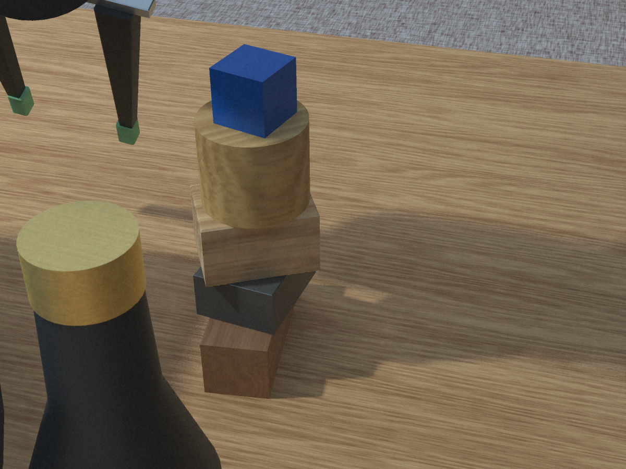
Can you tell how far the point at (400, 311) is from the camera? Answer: 582 millimeters.
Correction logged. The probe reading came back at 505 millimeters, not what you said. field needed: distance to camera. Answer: 505 millimeters.
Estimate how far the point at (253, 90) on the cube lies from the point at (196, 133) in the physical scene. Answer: 34 millimeters.
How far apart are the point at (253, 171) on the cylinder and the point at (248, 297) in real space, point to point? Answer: 64 millimeters.
